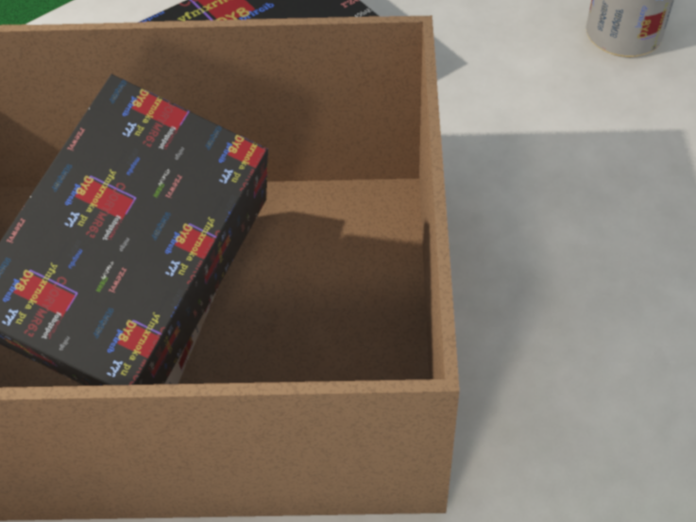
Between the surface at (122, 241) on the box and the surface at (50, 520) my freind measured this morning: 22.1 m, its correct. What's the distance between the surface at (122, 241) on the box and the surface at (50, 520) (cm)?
About 22.1 cm, going by the photo. Is 22.1 m a typo?
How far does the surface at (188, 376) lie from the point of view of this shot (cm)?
Estimated at 66.5 cm.
